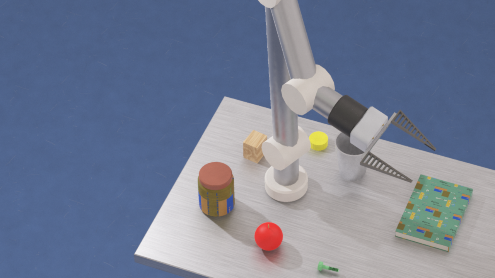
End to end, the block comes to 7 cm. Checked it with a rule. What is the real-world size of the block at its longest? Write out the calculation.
Real size = 7.0 cm, as given
No estimate is needed, so the answer is 7.0 cm.
